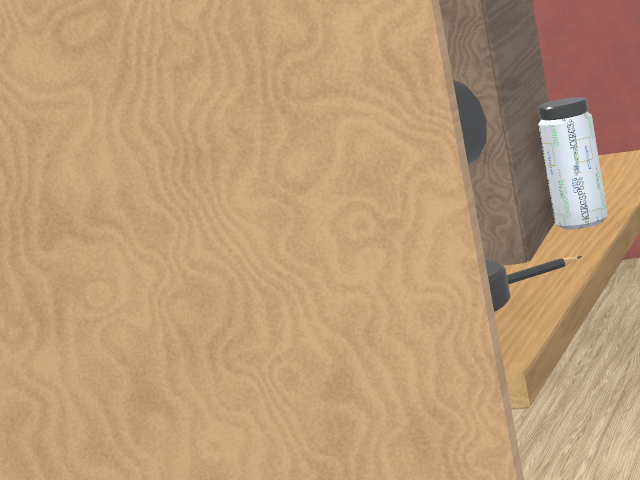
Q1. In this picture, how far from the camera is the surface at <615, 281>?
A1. 4.59m

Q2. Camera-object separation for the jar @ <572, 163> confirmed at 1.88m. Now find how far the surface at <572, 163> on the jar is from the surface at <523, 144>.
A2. 0.08m

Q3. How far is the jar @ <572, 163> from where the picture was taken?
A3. 1.88m

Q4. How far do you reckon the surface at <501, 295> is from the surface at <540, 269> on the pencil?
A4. 0.12m

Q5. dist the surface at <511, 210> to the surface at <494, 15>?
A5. 0.21m

